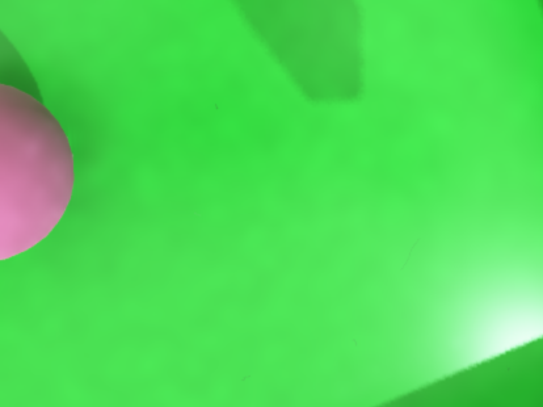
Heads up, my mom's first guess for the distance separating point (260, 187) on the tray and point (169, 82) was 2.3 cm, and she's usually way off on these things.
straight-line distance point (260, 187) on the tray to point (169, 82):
2.7 cm
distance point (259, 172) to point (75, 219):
3.8 cm
